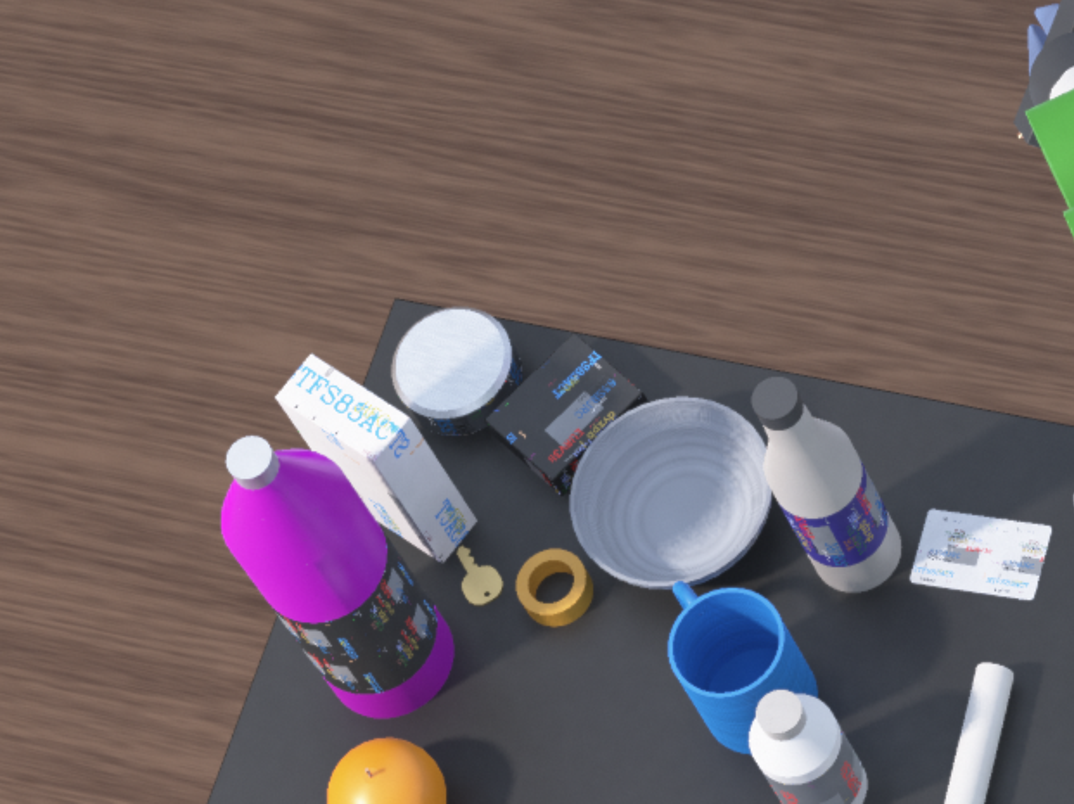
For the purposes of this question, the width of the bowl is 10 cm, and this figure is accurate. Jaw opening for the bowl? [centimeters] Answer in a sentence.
Measured across, the bowl comes to 10 cm.
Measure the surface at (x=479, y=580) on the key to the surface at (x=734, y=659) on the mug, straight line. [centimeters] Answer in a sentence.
The segment joining the surface at (x=479, y=580) on the key and the surface at (x=734, y=659) on the mug has a length of 14 cm.
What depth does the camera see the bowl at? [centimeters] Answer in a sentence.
The scene depth at the bowl is 320 cm.
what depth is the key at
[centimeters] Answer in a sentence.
Measured from the camera, the key is 321 cm away.
